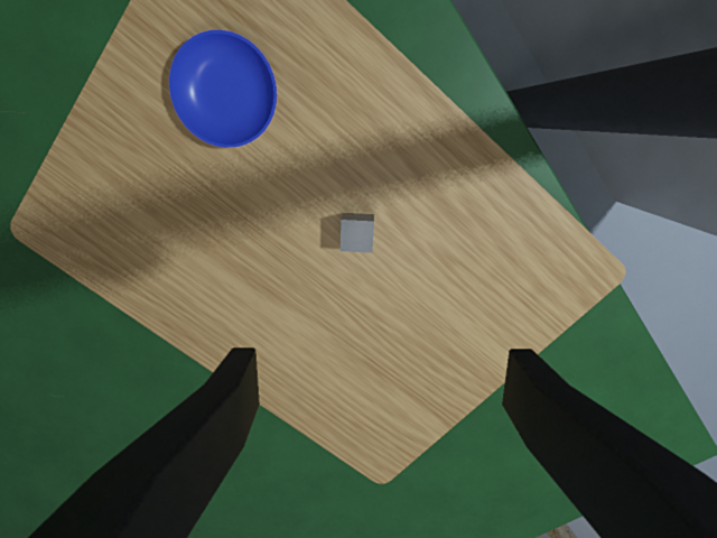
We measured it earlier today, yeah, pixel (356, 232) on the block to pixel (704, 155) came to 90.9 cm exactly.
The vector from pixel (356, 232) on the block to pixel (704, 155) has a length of 90.9 cm.
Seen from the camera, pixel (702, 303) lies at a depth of 170.4 cm.
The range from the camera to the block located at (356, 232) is 54 cm.
